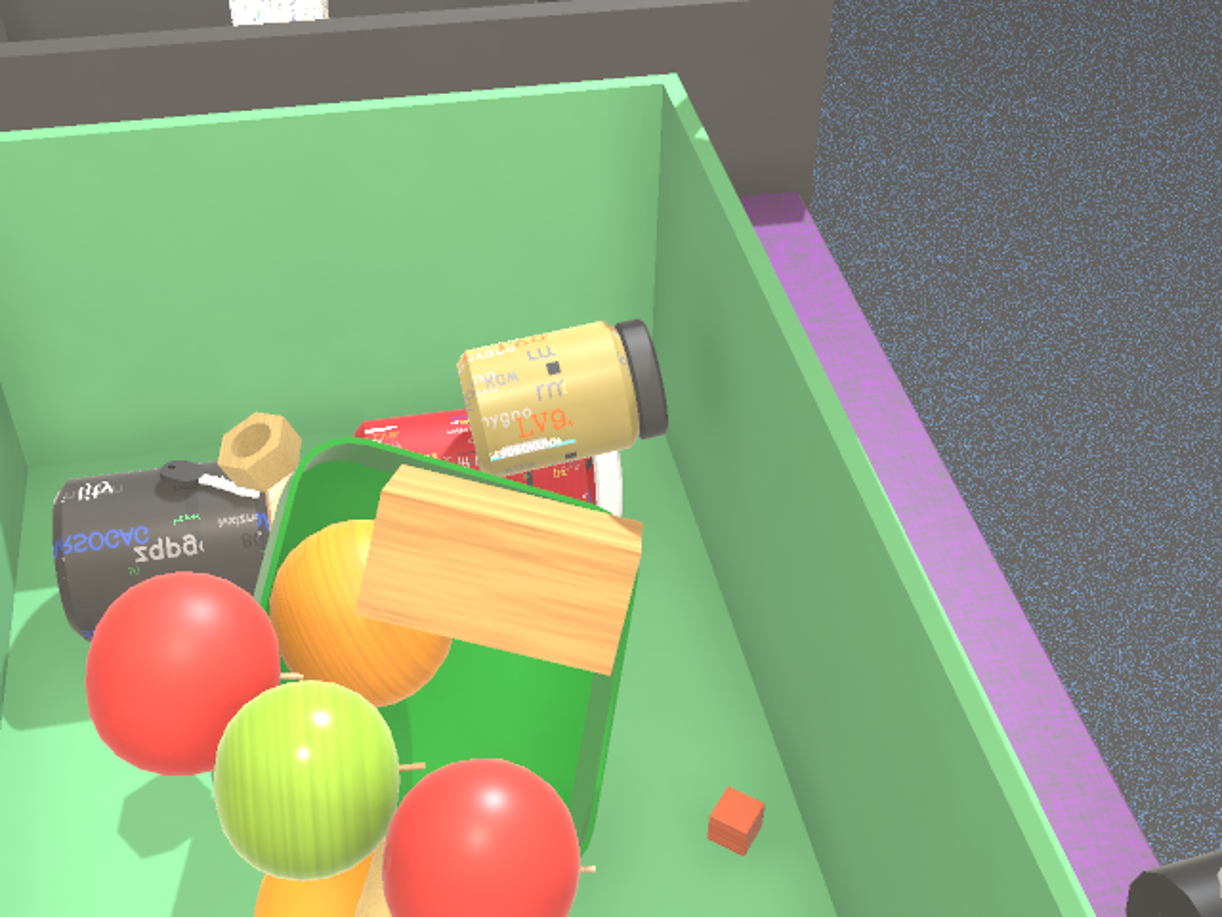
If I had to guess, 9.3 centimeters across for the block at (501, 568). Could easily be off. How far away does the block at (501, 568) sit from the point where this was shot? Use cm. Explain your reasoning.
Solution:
Real size ≈ 6.2 cm
Endpoints: (482, 645), (517, 494)
Size in pixels = sqrt((517 - 482)^2 + (645 - 494)^2) = 155 px
Focal length ≈ 1530 px
Depth = focal length * real size / size in pixels = 1530 * 6.2 / 155 = 61.2 cm
